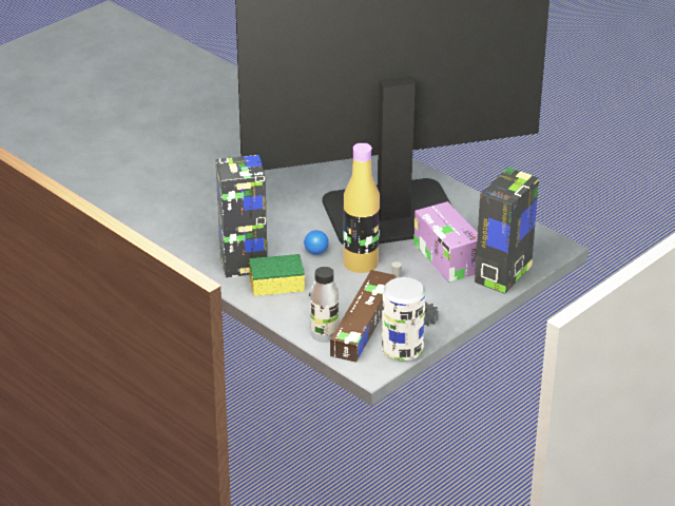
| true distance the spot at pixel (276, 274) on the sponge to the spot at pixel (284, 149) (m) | 0.22 |
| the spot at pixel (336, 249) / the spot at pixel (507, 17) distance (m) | 0.49 |
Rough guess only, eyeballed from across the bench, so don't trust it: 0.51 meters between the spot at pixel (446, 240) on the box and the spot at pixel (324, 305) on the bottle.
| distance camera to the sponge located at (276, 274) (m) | 2.83 |
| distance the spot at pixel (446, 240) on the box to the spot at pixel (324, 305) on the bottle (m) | 0.27 |
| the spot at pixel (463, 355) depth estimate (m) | 4.15 |
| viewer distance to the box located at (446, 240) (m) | 2.86 |
